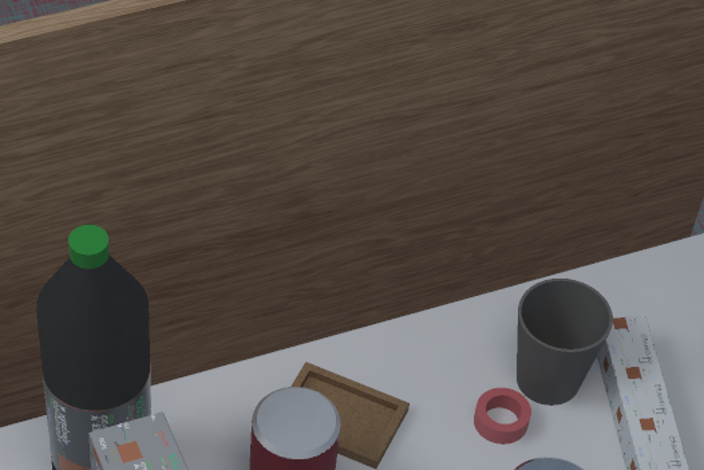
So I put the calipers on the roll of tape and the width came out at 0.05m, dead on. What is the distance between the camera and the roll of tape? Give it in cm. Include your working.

True size ≈ 5.0 cm (given)
Edges: (475, 409), (527, 422)
Size in pixels = √((527 − 475)² + (422 − 409)²) = 54 px
Focal length ≈ 1890 px
Distance = focal length × true size / size in pixels = 1890 × 5.0 / 54 = 175.0 cm
